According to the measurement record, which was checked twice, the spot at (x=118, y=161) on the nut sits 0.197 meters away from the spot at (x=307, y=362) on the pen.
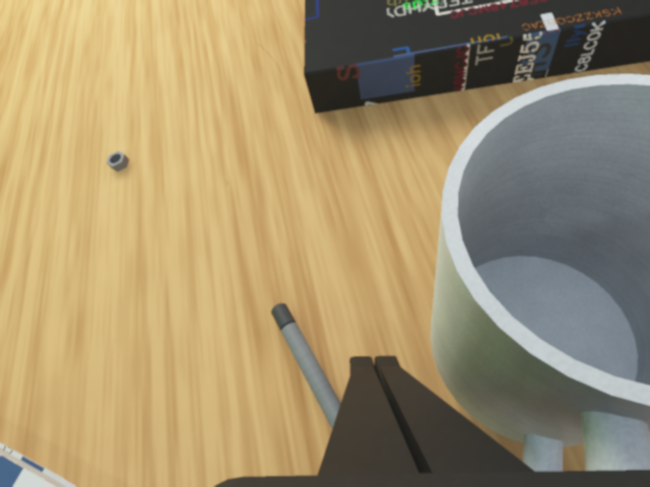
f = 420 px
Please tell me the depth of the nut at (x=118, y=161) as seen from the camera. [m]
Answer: 0.29 meters
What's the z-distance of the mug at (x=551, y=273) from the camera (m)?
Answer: 0.199 meters
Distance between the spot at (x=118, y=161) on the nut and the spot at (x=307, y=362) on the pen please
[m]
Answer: 0.197 meters
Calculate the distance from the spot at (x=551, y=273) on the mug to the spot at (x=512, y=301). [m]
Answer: 0.024 meters
